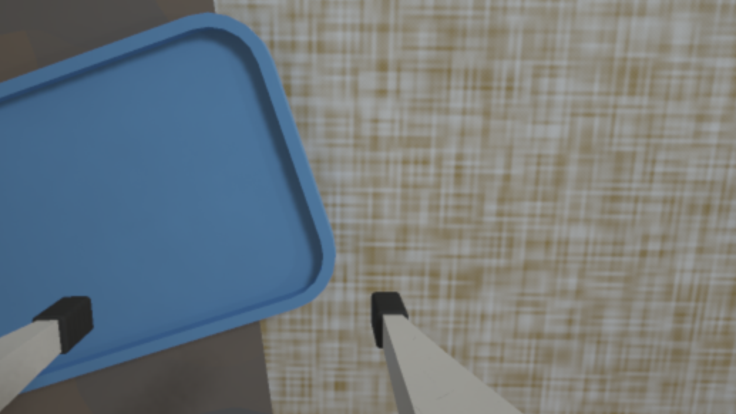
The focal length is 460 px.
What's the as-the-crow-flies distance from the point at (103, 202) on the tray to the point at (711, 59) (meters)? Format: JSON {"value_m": 0.327}
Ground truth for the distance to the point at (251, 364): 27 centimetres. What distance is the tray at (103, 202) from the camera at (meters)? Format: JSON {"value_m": 0.242}
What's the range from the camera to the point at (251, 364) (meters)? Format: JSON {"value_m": 0.27}
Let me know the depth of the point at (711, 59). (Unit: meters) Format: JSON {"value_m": 0.249}
